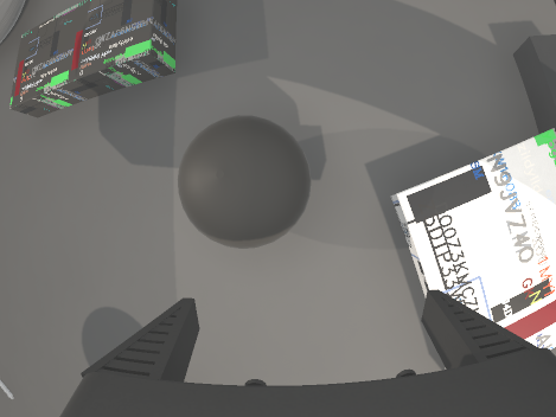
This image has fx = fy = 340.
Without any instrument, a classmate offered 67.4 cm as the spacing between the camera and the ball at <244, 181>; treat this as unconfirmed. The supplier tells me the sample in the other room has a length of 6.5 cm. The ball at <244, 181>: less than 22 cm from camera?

Yes

